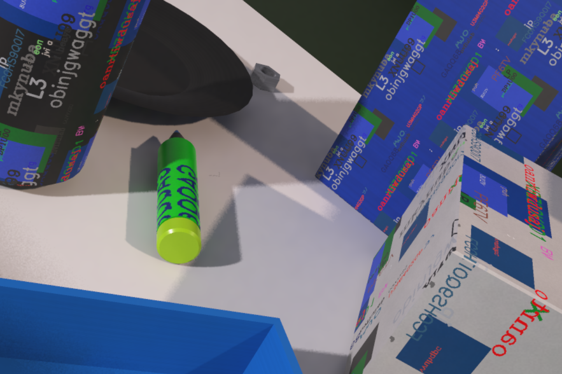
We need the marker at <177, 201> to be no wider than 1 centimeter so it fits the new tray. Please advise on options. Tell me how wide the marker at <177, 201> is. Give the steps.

Depth ≈ 33.4 cm
Edge pixels: (157, 197), (198, 197)
Apparent size = 198 - 157 = 41 px
Focal length ≈ 850 px
True size = depth * apparent size / focal length = 33.4 * 41 / 850 = 1.6 cm
